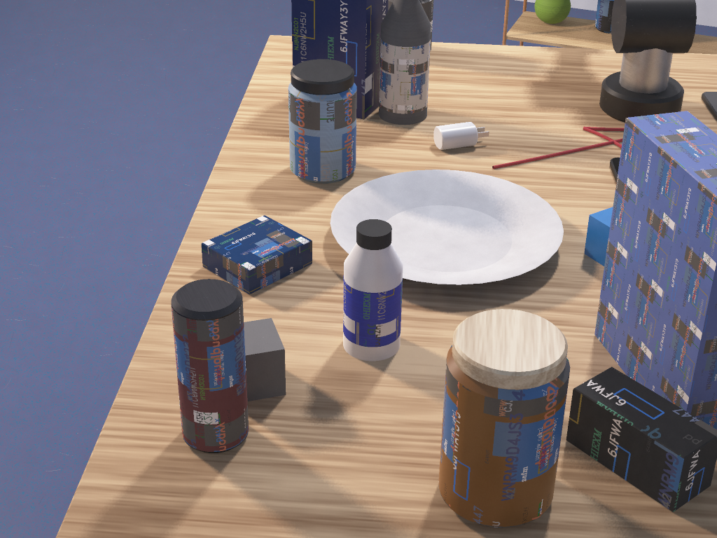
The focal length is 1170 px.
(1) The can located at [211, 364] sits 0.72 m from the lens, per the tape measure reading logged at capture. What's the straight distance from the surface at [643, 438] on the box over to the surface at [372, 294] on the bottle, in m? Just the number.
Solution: 0.211
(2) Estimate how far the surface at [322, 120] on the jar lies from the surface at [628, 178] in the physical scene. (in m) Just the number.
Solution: 0.338
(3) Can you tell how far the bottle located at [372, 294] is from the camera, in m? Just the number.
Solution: 0.819
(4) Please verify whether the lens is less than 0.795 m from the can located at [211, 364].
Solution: yes
